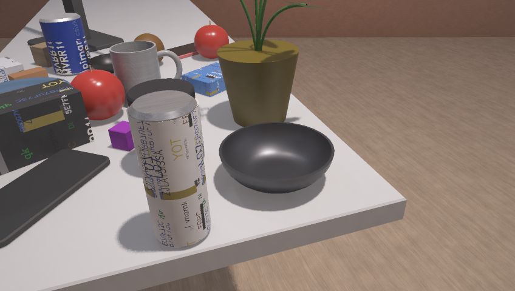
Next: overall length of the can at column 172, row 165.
about 13.8 cm
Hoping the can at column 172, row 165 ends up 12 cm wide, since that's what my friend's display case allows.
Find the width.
about 5 cm
